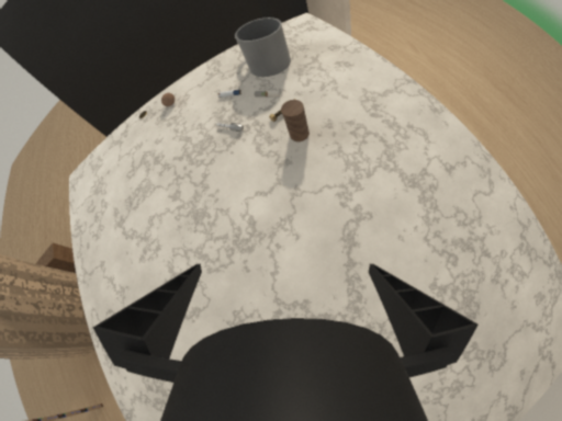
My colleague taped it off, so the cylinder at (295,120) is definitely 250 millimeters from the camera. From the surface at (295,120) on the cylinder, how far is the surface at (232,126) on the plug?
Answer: I get 99 millimeters.
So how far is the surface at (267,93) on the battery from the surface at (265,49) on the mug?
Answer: It comes to 65 millimeters.
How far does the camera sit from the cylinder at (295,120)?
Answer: From what you told me, 250 millimeters.
